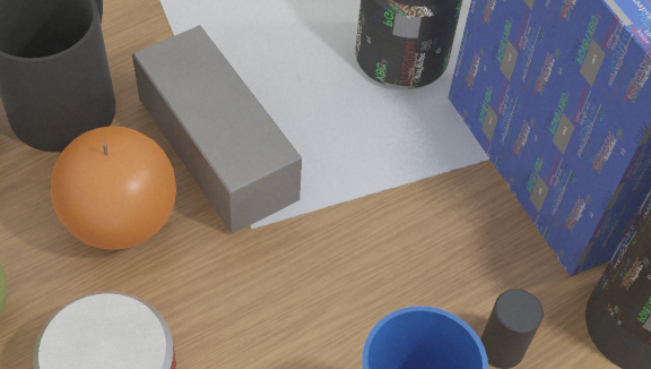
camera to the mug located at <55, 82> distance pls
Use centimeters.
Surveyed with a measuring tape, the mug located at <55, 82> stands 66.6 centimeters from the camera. 66.6 centimeters
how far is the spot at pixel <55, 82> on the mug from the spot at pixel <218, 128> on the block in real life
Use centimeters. About 11.3 centimeters
